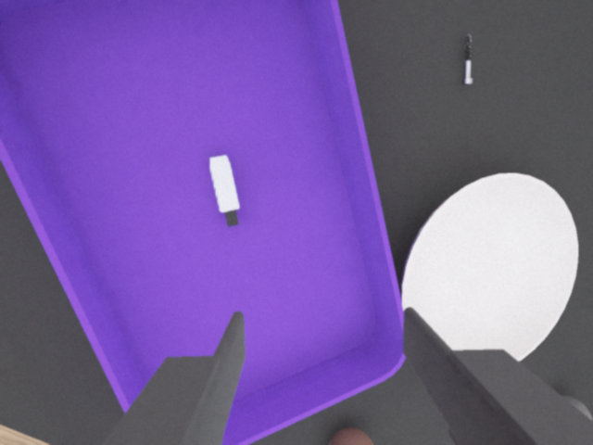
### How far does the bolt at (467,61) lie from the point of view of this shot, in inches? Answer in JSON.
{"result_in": 12.3}

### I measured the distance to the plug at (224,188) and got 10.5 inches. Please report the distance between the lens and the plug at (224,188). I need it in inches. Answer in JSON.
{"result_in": 10.5}

